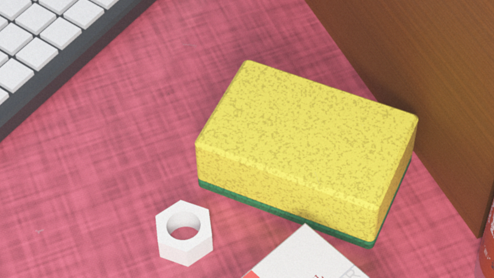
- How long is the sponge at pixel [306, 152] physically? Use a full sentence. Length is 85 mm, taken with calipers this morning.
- The longest visible dimension of the sponge at pixel [306, 152] is 85 mm.
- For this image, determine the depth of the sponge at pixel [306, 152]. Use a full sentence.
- The distance from the camera to the sponge at pixel [306, 152] is 437 mm.
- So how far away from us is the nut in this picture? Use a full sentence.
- The nut has a depth from the camera of 447 mm.
